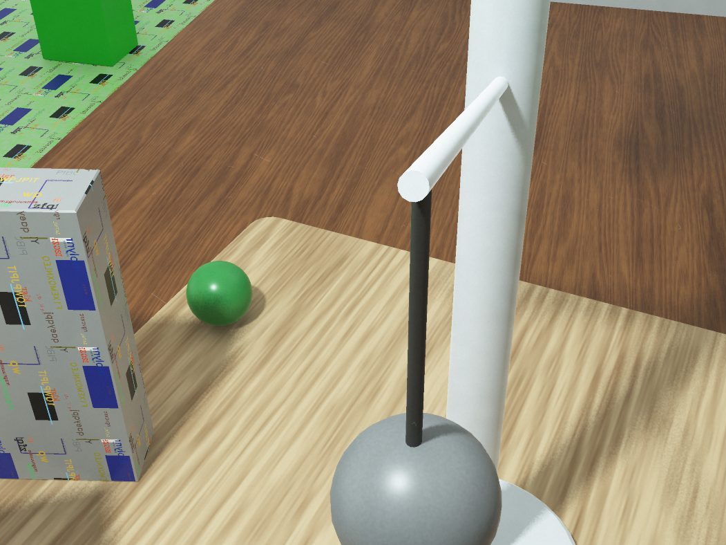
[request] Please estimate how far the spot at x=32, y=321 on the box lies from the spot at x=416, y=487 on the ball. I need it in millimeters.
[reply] 331 mm.
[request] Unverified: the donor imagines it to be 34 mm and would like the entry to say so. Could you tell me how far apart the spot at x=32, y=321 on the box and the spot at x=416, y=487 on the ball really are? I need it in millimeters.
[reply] 331 mm.
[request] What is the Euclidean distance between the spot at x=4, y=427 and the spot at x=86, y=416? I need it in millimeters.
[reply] 48 mm.
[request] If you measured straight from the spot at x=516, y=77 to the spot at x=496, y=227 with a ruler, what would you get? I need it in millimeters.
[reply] 58 mm.
